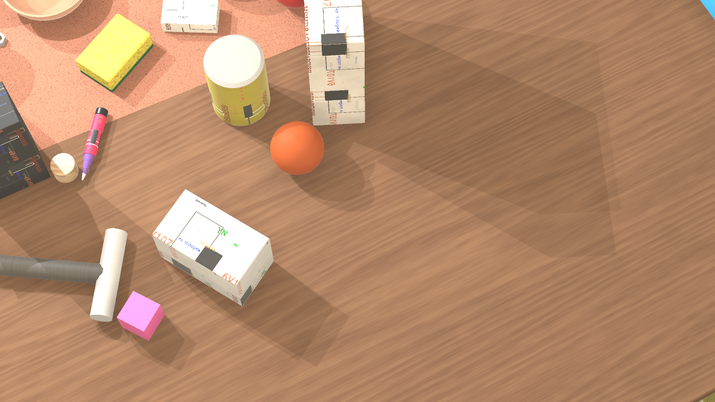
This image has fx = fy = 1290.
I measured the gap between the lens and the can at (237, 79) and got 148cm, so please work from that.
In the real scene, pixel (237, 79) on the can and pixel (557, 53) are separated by 41cm, point to point.
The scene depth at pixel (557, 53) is 161cm.
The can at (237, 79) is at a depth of 148cm.
